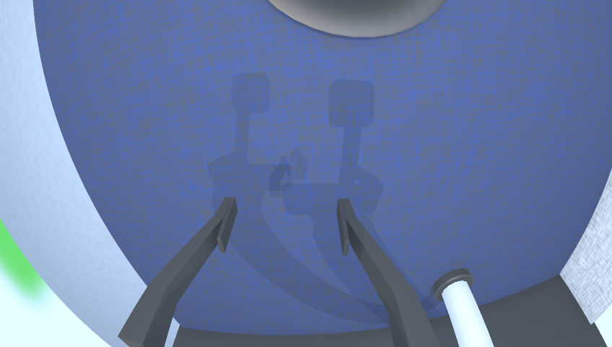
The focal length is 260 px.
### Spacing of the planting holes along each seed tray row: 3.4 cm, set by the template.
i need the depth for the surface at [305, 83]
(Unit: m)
Approximately 0.272 m.

